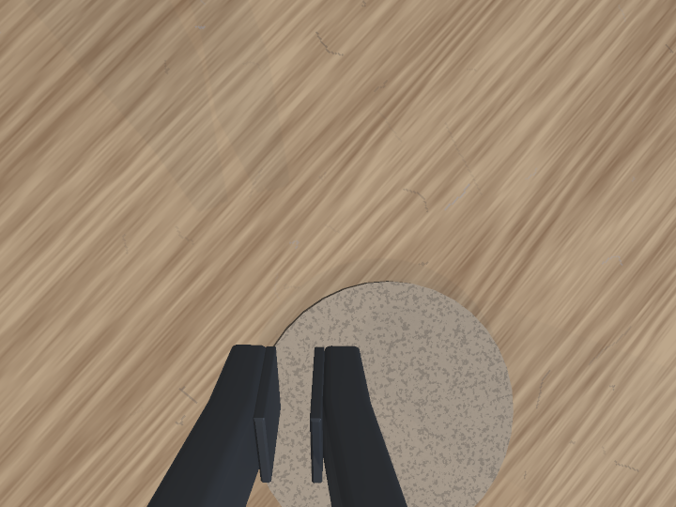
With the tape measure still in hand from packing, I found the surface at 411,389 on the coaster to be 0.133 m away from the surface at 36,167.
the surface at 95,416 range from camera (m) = 0.151
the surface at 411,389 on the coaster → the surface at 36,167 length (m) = 0.133
